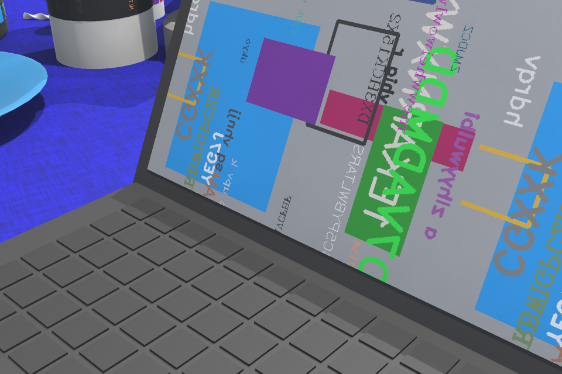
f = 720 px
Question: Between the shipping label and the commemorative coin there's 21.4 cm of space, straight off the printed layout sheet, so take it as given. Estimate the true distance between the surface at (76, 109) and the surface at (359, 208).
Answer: Approximately 28.8 cm.

